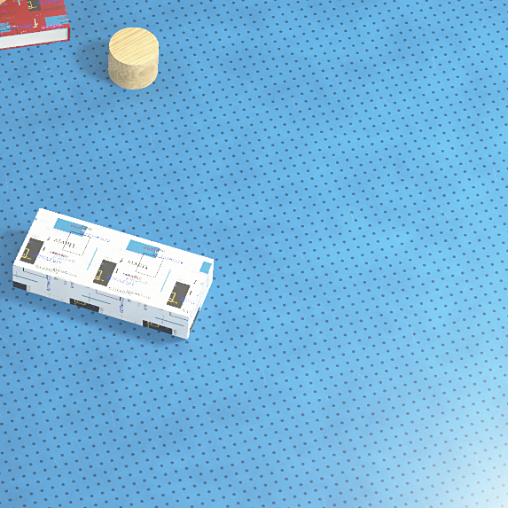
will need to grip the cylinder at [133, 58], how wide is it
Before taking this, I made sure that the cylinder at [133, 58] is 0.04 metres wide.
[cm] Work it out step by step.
Physical span = 4.0 cm, as given
There's nothing to calculate: the width is 4.0 cm.
